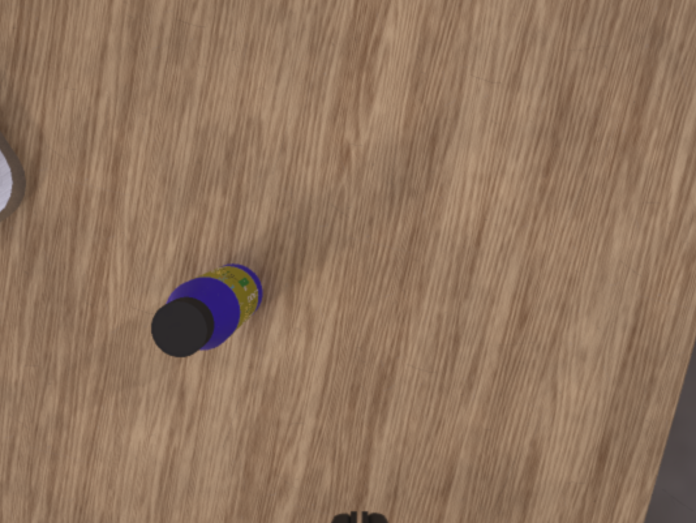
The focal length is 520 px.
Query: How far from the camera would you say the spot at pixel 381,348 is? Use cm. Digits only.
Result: 38.4
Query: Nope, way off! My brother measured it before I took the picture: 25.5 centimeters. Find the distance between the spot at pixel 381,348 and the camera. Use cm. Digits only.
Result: 25.5
